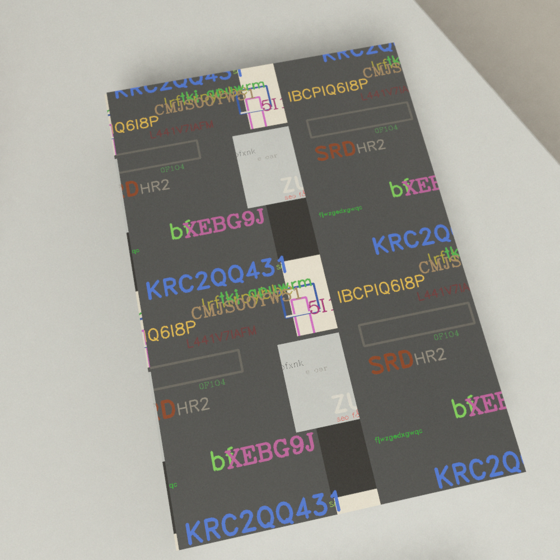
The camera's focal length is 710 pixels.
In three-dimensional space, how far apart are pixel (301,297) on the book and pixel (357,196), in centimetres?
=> 4.5
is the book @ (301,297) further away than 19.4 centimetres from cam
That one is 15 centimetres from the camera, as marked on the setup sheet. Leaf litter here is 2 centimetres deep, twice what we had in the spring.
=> No.
